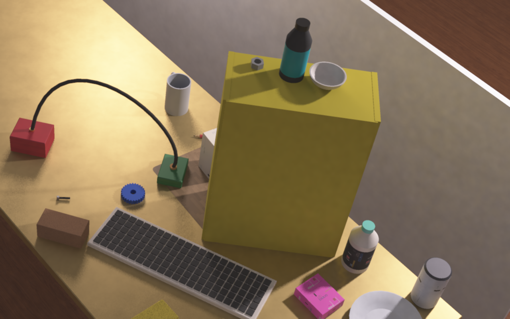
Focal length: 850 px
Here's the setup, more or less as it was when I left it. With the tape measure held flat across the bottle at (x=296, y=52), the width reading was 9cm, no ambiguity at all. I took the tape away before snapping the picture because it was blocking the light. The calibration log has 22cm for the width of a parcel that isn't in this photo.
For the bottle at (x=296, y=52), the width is 9cm.
